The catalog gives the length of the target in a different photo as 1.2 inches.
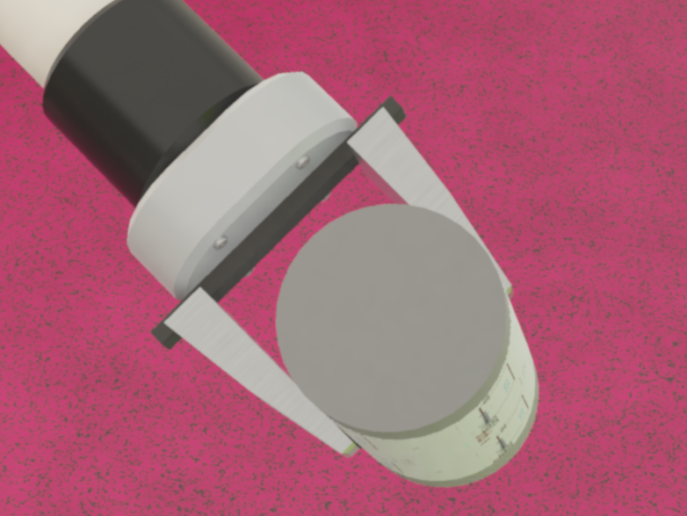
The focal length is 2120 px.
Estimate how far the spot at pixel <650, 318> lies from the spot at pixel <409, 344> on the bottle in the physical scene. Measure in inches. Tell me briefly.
Just about 25 inches.
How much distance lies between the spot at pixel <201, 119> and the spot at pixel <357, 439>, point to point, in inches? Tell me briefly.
My estimate is 4.6 inches.
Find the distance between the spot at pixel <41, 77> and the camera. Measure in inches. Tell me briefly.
The spot at pixel <41, 77> sits about 25.9 inches away.
